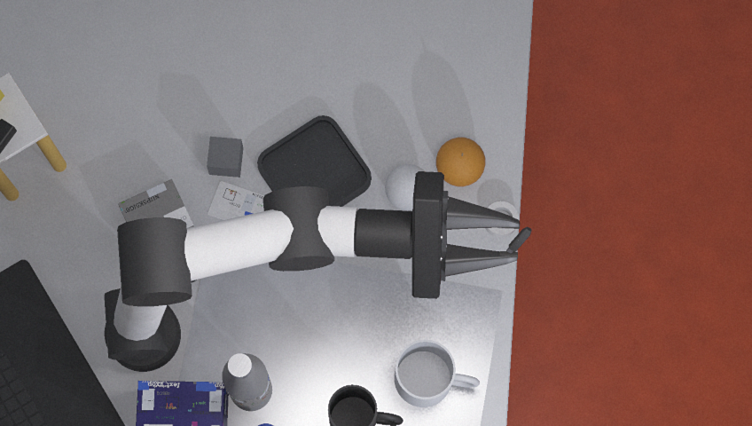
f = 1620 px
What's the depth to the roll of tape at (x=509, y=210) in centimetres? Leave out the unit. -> 233
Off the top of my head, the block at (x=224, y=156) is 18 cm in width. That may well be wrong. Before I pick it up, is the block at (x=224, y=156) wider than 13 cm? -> no
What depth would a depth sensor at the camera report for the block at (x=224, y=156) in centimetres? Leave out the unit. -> 232
